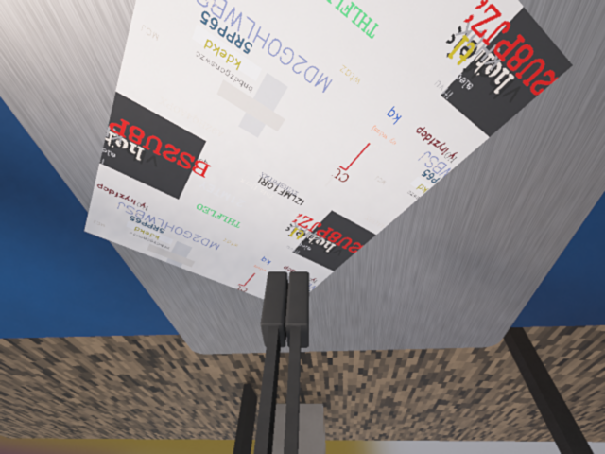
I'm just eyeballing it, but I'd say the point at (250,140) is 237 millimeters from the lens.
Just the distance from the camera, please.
200 millimeters
